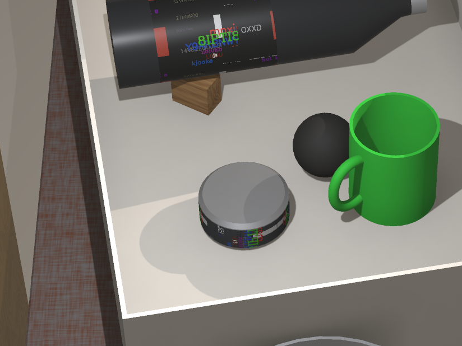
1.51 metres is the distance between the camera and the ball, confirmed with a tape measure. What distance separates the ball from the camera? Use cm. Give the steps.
Depth = 151.0 cm (your figure)
There's nothing to calculate: the depth is 151.0 cm.
